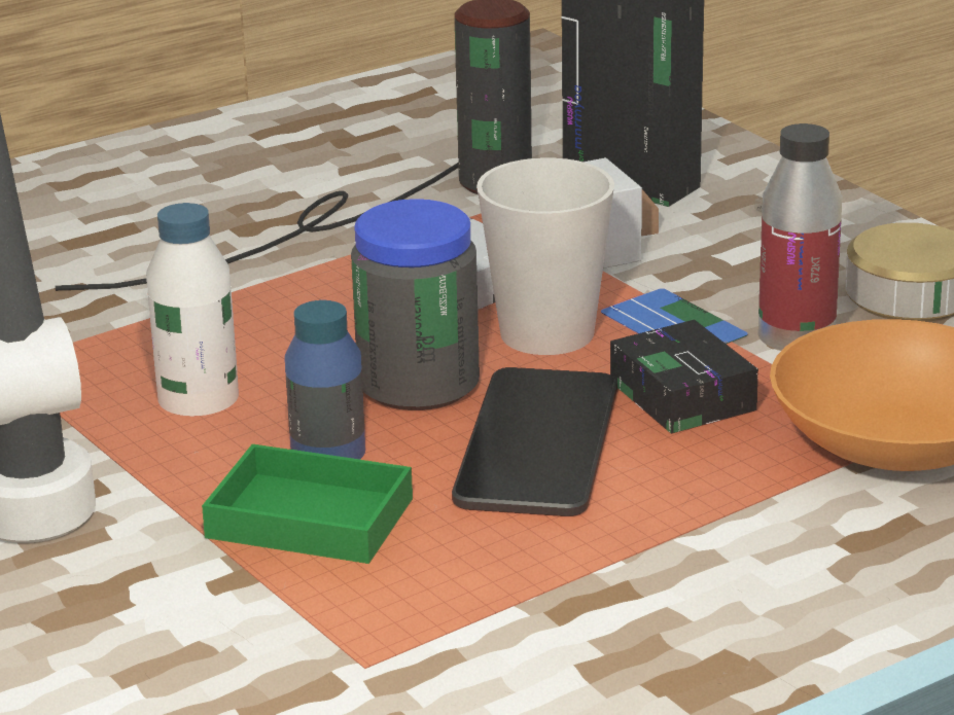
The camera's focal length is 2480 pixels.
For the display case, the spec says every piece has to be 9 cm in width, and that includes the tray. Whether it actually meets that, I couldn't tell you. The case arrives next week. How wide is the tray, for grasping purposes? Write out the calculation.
Distance from the camera ≈ 137.4 cm
Edge pixels: (214, 489), (401, 517)
Span in pixels = √((401 − 214)² + (517 − 489)²) = 189 px
Physical span = distance from the camera × span in pixels / focal length = 137.4 × 189 / 2480 = 10.5 cm
